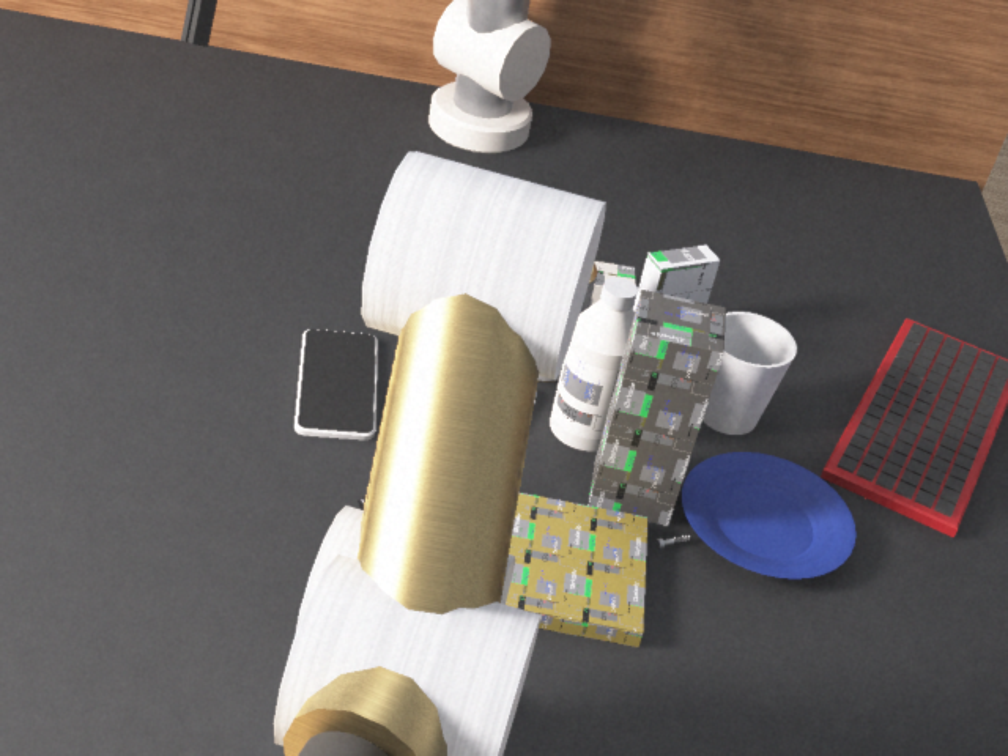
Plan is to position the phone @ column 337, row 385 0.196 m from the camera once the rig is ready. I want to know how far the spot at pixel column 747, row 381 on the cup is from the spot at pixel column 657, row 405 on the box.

Just about 0.171 m.

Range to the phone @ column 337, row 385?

Around 1.296 m.

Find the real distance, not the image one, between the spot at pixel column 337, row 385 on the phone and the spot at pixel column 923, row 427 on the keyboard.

~0.573 m

